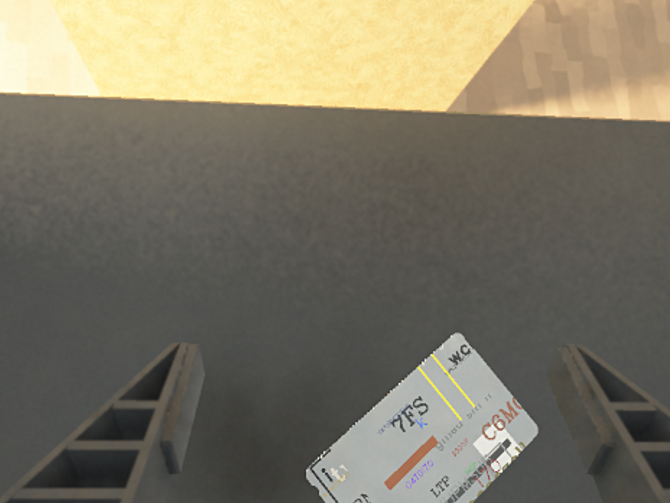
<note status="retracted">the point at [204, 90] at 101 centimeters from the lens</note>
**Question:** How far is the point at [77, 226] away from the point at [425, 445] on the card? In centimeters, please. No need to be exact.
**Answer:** About 16 centimeters.

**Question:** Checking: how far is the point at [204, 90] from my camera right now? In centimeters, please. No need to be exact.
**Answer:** About 92 centimeters.

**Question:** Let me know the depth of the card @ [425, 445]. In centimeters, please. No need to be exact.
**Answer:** About 21 centimeters.

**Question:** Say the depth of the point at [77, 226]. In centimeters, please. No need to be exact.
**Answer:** About 21 centimeters.

